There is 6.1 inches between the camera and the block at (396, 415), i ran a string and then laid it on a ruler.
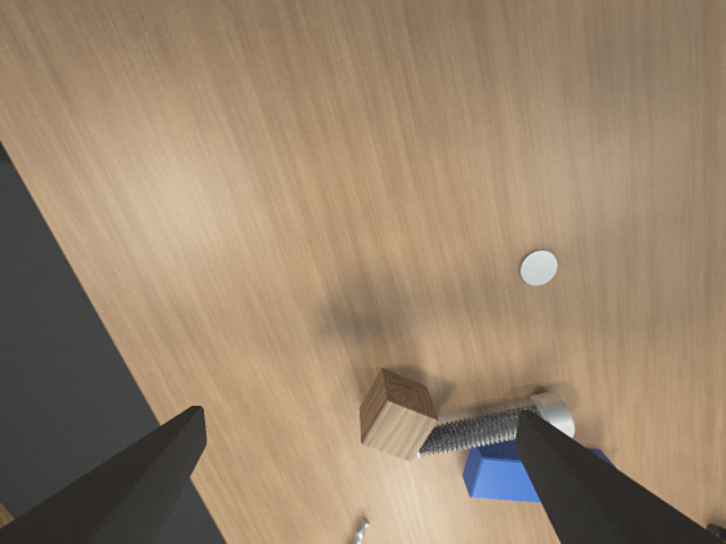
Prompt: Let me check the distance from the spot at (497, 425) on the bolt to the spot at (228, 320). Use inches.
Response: around 5.3 inches

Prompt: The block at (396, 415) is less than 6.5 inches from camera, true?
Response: yes

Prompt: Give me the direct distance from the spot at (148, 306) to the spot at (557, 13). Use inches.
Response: around 7.9 inches

